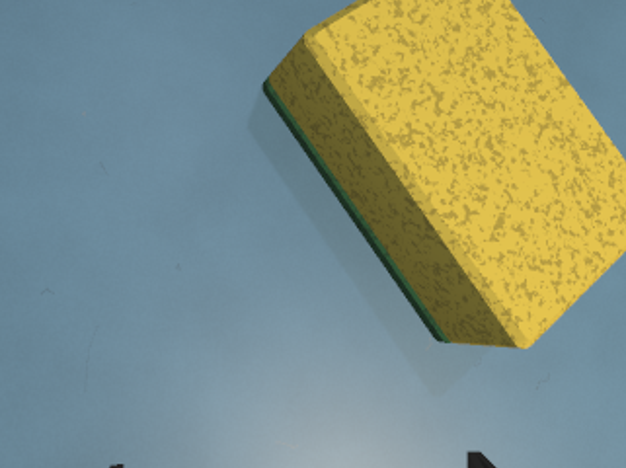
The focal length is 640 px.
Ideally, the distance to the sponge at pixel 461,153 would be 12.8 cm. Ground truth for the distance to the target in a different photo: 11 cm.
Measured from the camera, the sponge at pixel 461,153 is 15.4 cm away.
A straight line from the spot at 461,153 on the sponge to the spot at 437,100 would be 1.4 cm long.
